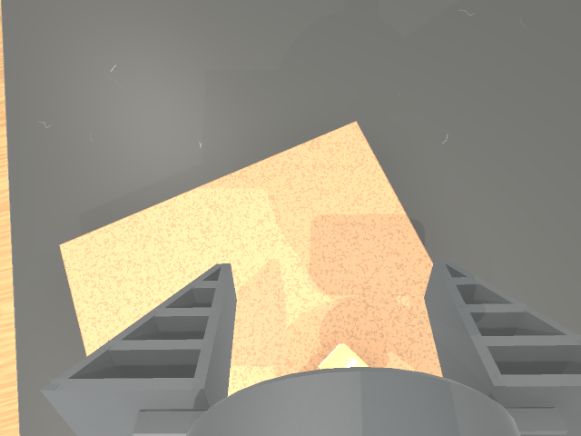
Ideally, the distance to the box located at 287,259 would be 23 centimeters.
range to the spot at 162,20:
29.9 centimeters
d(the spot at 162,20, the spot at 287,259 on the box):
20.4 centimeters
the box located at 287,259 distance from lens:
21.7 centimeters
